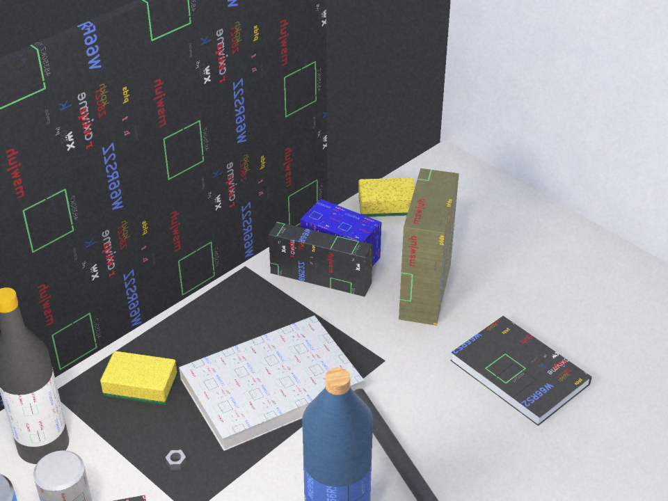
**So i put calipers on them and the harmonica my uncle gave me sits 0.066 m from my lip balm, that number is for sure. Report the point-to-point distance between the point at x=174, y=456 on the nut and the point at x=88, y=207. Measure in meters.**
approx. 0.68 m

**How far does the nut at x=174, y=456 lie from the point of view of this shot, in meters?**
approx. 1.64 m

